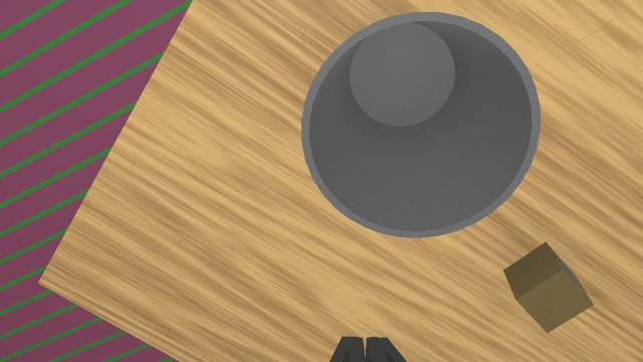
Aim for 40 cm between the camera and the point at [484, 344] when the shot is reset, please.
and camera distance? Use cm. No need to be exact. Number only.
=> 35
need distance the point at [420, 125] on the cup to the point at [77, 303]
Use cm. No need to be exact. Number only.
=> 25
